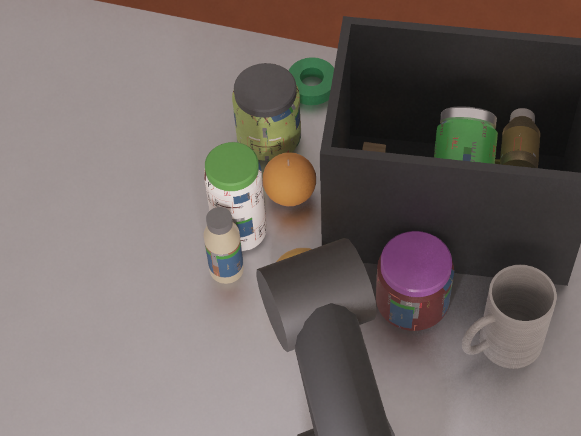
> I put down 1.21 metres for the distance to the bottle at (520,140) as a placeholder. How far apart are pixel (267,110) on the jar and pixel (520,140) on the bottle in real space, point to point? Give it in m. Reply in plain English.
About 0.31 metres.
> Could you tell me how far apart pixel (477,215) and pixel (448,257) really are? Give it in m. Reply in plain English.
It comes to 0.06 metres.
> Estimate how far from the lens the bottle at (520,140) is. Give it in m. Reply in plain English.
Somewhere near 1.46 metres.
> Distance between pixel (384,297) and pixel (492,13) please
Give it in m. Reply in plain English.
Somewhere around 0.73 metres.
